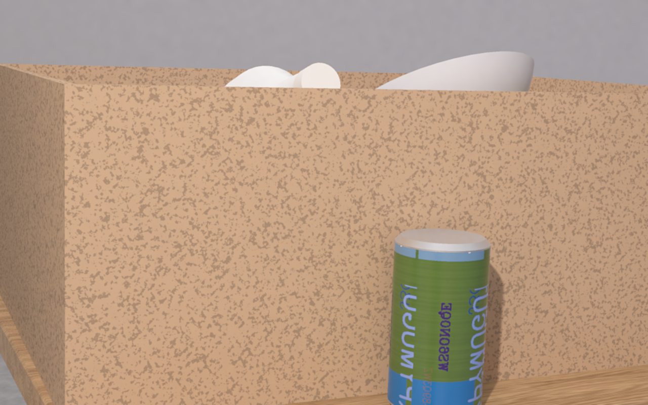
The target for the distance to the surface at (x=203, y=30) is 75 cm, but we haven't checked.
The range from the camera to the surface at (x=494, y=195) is 77.9 cm.
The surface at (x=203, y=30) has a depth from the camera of 355.3 cm.
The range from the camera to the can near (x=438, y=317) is 70.1 cm.
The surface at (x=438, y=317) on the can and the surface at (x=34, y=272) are 30.7 cm apart.
